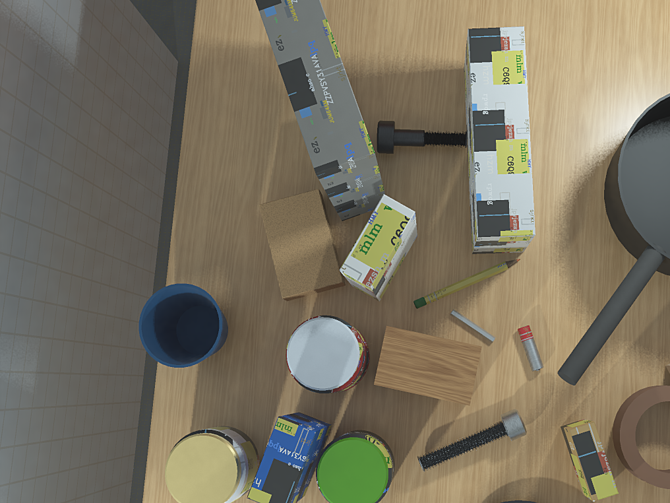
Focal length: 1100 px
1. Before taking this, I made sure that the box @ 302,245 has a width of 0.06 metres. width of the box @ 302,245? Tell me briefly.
From what you told me, 0.06 metres.
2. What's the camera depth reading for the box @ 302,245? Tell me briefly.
Depth: 1.04 metres.
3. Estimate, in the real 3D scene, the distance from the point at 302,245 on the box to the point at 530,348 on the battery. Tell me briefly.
0.24 metres
